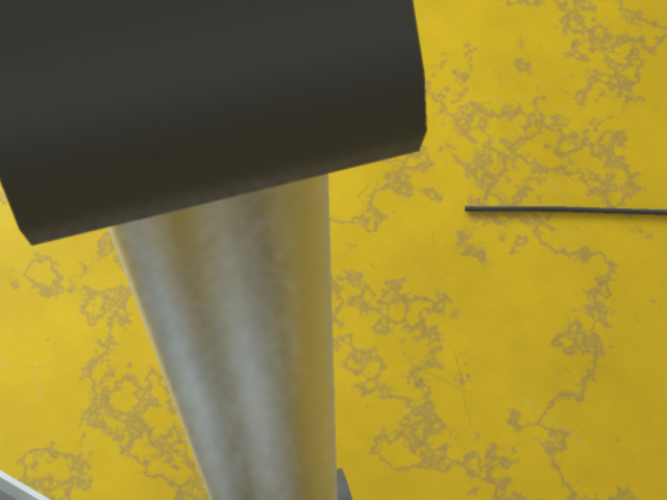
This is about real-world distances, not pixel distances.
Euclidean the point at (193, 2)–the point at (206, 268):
90 millimeters
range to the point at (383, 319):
959 millimeters
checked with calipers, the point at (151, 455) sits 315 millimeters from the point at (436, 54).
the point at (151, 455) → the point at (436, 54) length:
315 millimeters
